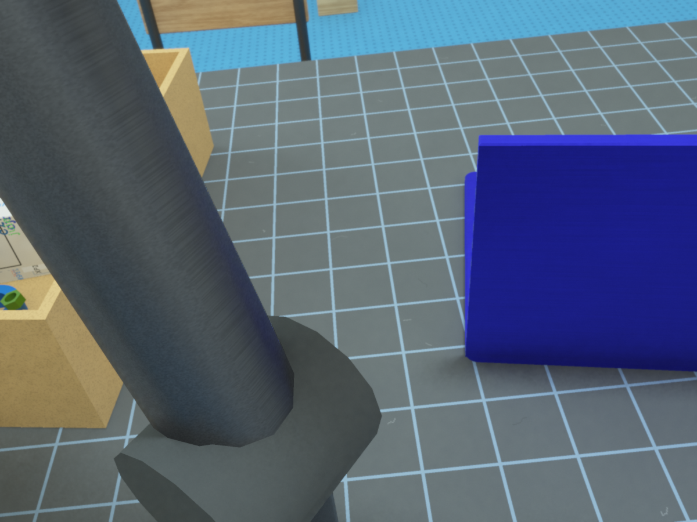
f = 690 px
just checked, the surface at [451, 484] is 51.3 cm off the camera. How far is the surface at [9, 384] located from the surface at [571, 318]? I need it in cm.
44.1 cm

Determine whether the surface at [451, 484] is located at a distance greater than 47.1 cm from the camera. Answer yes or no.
Yes

